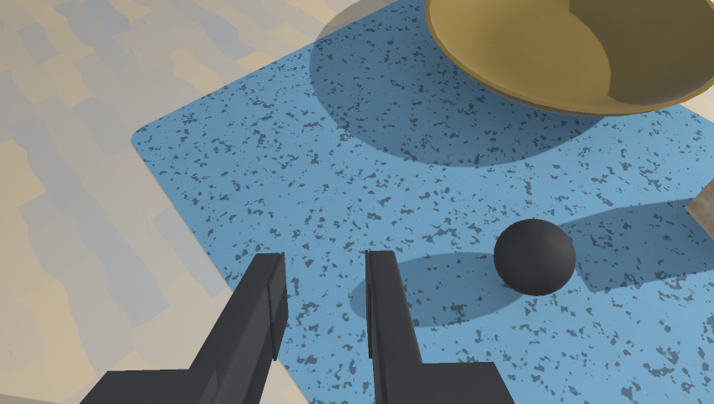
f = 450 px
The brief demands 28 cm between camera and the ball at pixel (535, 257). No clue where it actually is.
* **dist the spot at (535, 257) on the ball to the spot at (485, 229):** 4.4 cm
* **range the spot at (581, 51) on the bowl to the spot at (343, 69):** 15 cm
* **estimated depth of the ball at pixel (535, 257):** 17.4 cm
